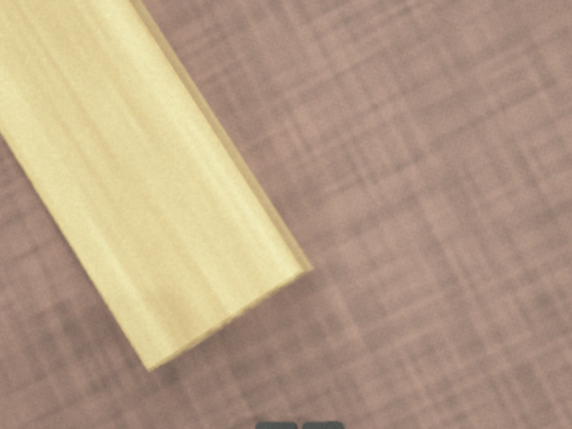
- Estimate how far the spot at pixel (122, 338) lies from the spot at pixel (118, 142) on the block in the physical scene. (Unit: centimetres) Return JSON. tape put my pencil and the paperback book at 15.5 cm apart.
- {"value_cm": 5}
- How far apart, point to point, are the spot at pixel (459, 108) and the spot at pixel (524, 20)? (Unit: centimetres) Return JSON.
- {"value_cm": 2.5}
